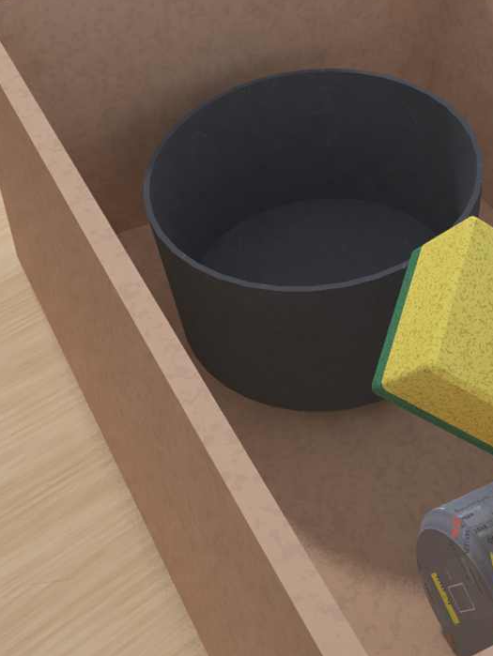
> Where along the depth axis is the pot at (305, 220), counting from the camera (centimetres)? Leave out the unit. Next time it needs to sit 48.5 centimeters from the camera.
58.1
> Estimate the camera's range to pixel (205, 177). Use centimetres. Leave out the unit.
54.5
